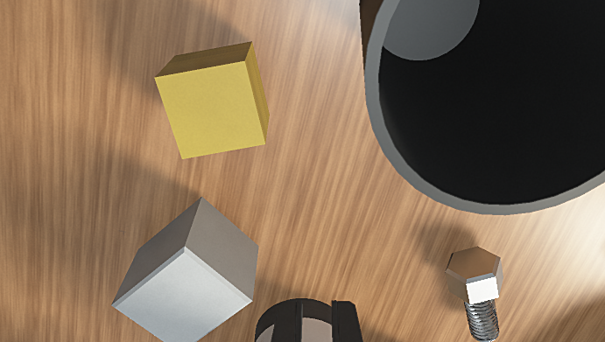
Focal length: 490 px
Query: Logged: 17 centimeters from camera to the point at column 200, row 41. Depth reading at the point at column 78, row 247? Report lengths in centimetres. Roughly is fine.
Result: About 21 centimeters.
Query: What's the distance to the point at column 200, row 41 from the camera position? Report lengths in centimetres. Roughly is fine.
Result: 17 centimeters.
